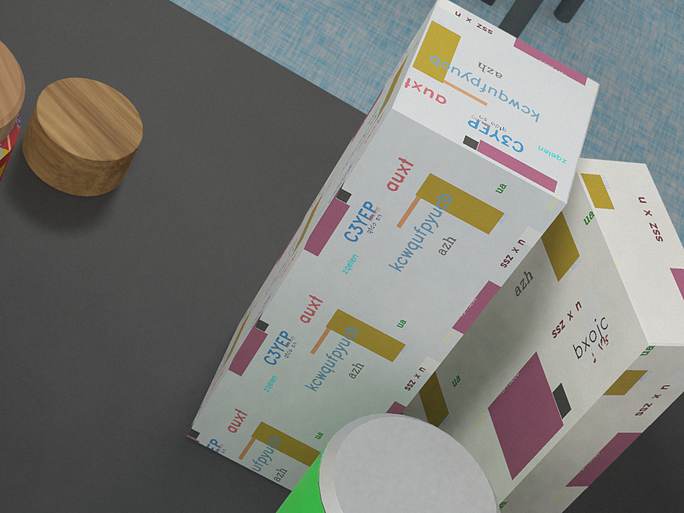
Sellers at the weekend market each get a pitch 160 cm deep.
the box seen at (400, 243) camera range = 58.8 cm
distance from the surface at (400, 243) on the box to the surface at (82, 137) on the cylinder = 21.8 cm
